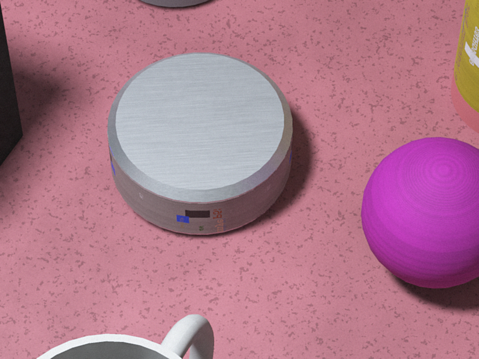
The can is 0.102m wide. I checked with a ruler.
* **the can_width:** 0.102m
